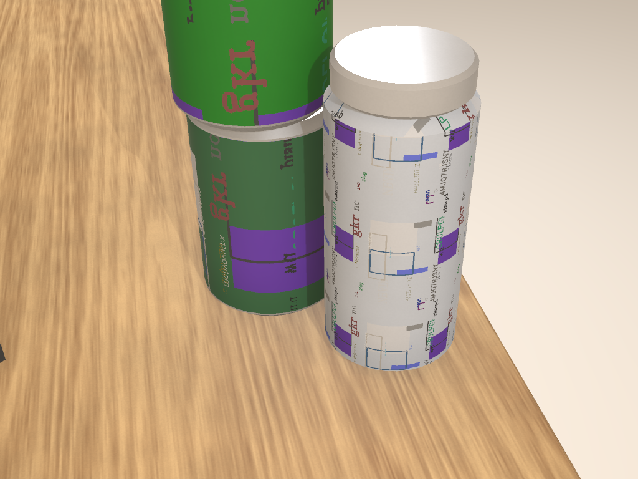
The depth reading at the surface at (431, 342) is 15.6 inches.
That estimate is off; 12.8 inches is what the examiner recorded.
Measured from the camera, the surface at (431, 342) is 12.8 inches away.
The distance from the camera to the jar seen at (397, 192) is 11 inches.
